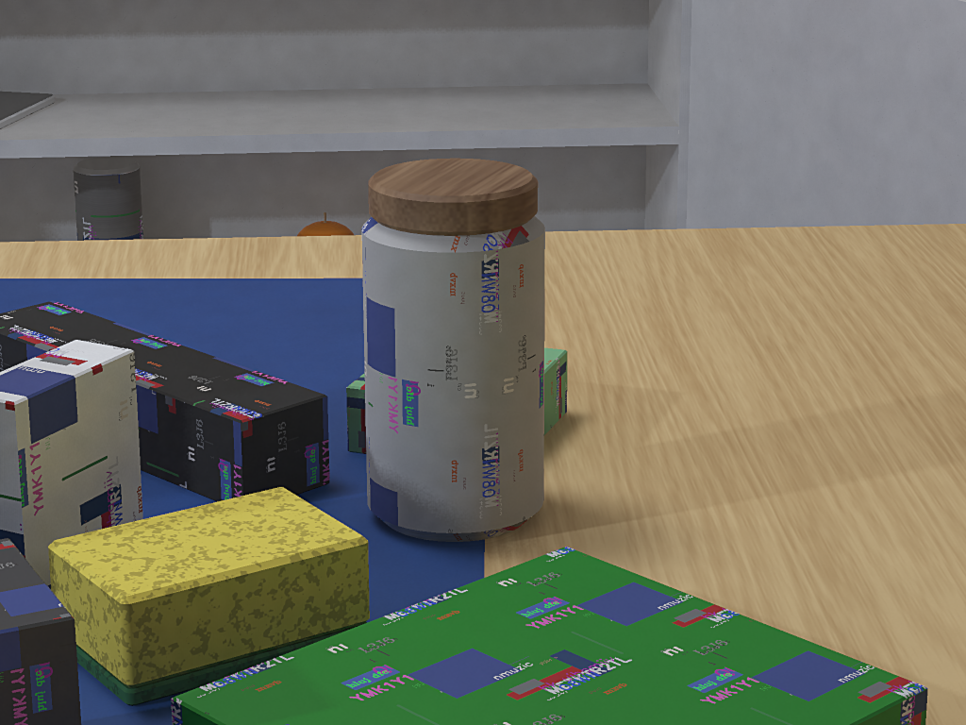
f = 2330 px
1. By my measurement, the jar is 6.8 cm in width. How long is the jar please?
14.6 cm
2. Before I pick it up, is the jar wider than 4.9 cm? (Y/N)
Y
